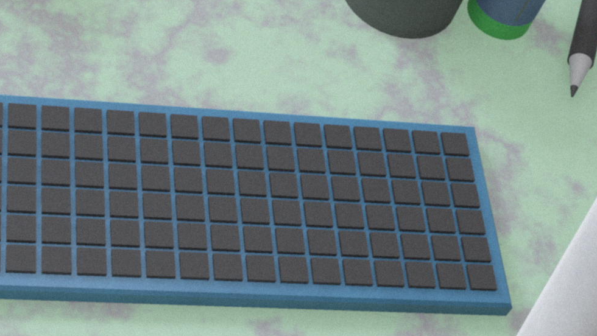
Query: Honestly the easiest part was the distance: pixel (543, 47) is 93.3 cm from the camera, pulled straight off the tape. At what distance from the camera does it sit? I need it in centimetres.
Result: 93.3 cm
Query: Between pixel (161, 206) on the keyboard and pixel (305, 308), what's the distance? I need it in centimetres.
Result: 9.7 cm
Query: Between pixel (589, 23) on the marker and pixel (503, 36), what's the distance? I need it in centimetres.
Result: 5.9 cm
